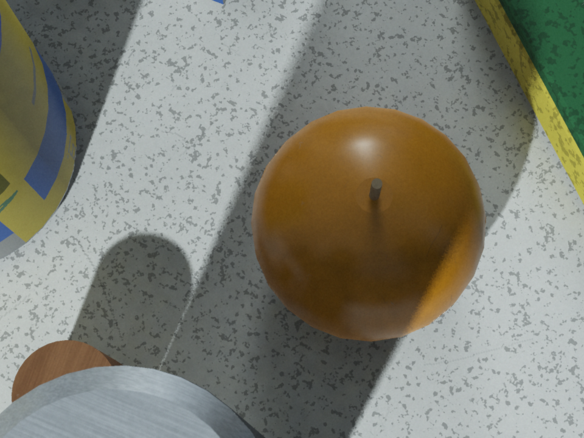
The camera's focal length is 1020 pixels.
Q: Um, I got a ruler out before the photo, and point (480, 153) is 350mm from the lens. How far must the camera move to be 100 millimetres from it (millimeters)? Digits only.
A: 250
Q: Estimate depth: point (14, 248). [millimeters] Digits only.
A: 338
